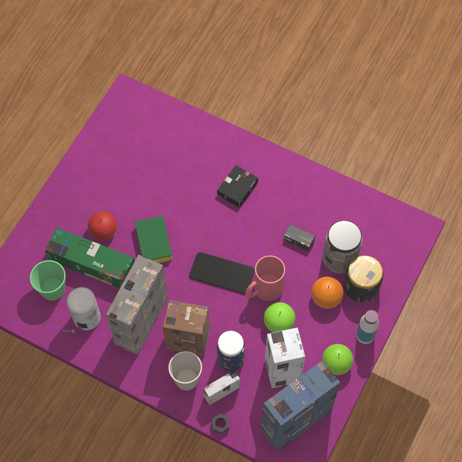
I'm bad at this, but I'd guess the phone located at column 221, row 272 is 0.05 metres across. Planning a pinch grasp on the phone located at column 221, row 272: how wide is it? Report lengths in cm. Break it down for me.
Distance from the camera ≈ 265.5 cm
Edges: (218, 286), (225, 259)
Size in pixels = √((225 − 218)² + (286 − 259)²) = 28 px
Focal length ≈ 1080 px
Real size = distance from the camera × size in pixels / focal length = 265.5 × 28 / 1080 = 6.9 cm
